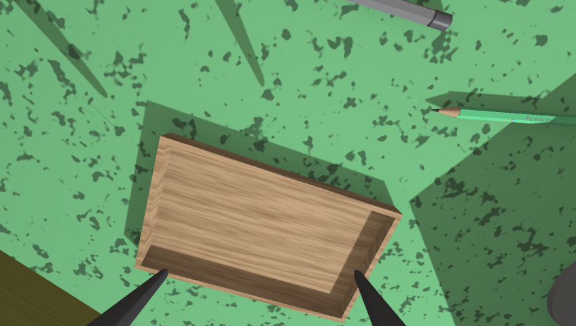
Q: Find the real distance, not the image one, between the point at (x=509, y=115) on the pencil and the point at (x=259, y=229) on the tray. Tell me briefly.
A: About 0.178 meters, straight-line.
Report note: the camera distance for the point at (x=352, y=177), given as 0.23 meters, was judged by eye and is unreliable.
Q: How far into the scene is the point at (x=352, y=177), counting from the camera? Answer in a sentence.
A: It's roughly 0.161 meters from the lens.
